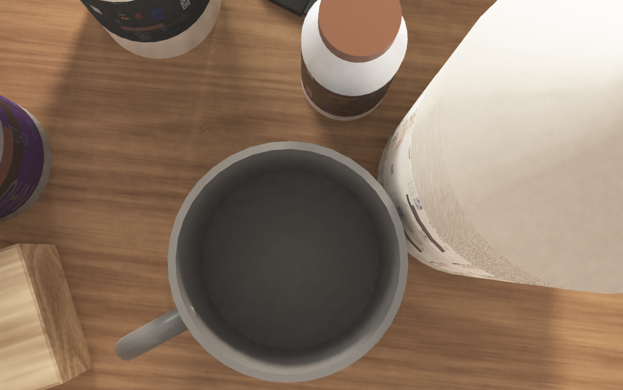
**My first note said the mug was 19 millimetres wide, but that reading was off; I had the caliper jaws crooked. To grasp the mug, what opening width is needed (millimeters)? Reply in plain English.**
In reality, the mug is 89 millimetres wide.

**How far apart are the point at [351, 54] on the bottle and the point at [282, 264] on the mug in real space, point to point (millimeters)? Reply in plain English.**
As the crow flies, the point at [351, 54] on the bottle to the point at [282, 264] on the mug is 153 millimetres.

